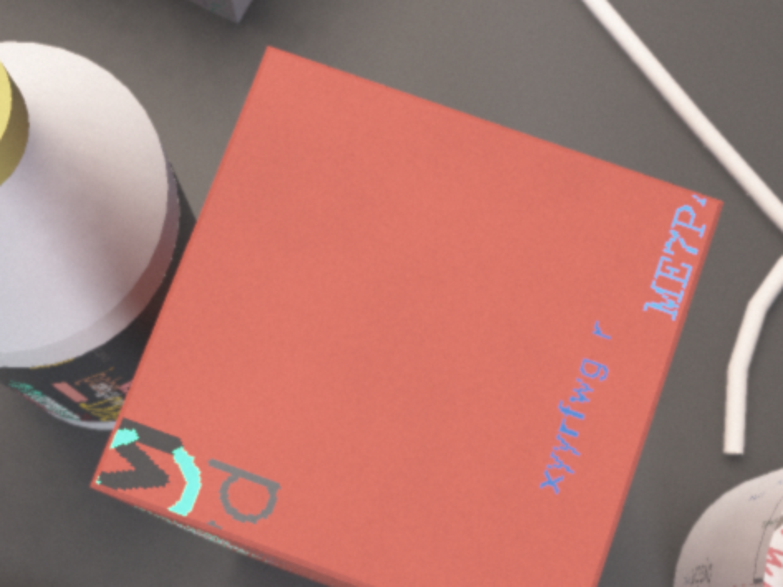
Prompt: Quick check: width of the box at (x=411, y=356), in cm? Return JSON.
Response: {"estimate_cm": 7.2}

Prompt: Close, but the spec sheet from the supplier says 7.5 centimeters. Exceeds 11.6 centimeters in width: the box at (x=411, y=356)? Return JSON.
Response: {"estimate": false}

